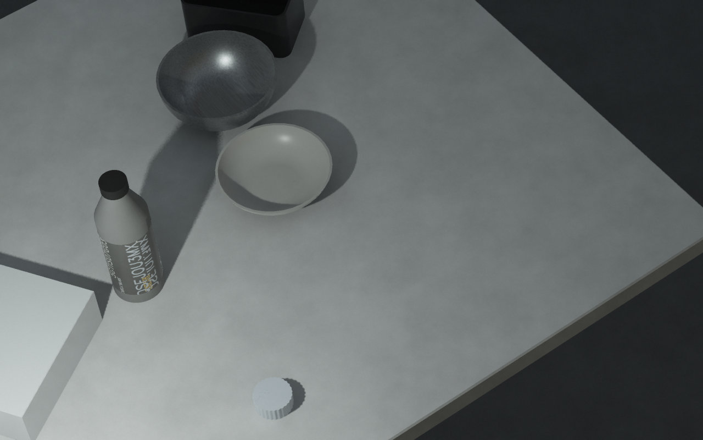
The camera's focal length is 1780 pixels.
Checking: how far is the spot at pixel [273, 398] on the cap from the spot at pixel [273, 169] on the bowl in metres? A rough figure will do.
Approx. 0.3 m.

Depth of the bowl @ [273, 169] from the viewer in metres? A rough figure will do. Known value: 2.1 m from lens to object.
2.1 m.

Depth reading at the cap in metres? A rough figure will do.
Approx. 1.9 m.

